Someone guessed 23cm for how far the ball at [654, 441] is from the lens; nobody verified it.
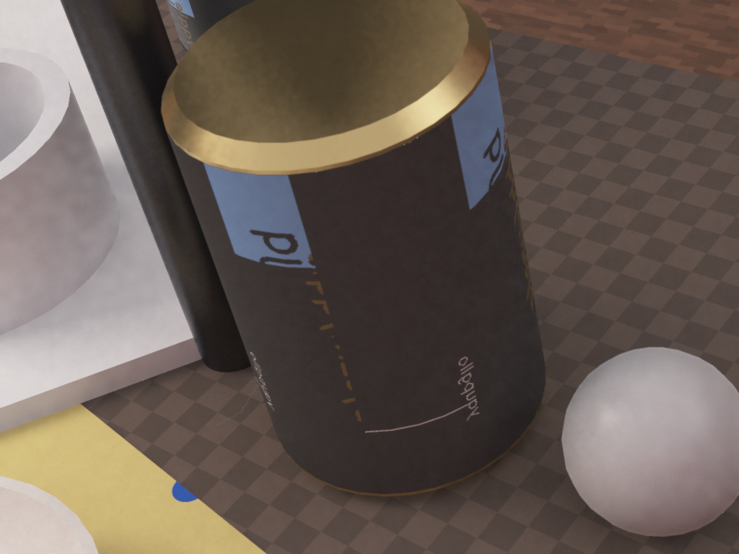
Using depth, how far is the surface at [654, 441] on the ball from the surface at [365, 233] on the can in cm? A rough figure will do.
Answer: 8cm
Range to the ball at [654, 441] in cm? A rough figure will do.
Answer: 29cm
